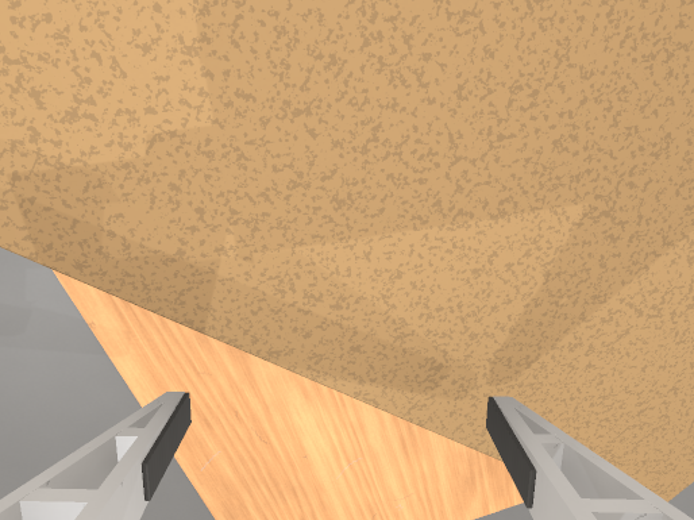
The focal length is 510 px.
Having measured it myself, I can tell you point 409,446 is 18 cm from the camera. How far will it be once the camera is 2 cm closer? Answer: 16 cm
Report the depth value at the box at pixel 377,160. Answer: 9.5 cm
